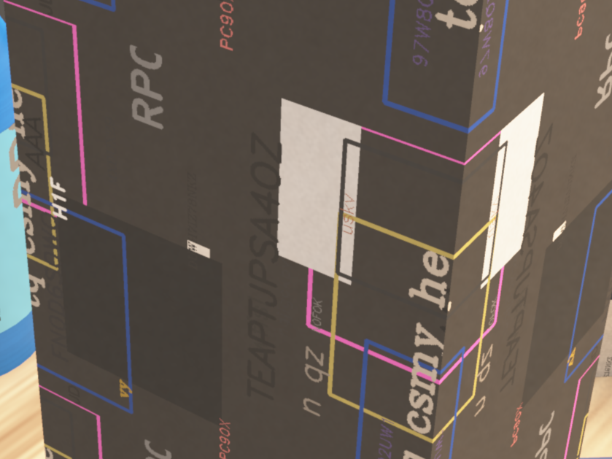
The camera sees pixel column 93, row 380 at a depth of 24.9 centimeters.
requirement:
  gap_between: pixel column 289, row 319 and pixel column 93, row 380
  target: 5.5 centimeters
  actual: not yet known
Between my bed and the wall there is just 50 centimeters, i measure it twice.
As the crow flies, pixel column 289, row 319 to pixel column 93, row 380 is 5 centimeters.
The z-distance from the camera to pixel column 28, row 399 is 40.7 centimeters.
